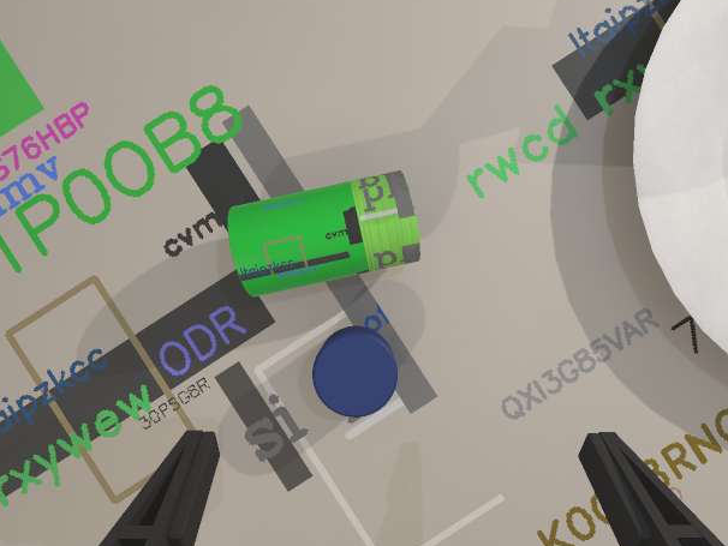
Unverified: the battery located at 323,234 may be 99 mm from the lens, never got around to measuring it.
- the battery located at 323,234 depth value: 147 mm
